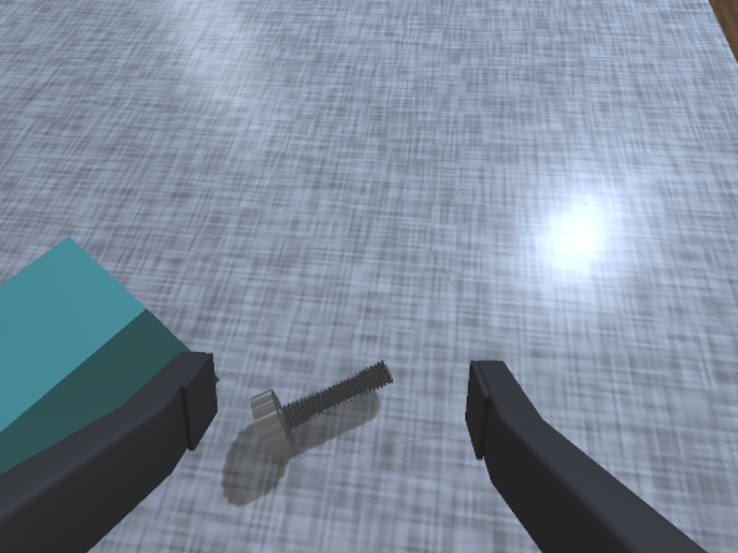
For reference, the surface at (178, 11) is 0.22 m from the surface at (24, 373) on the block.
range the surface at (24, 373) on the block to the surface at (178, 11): 0.22 m
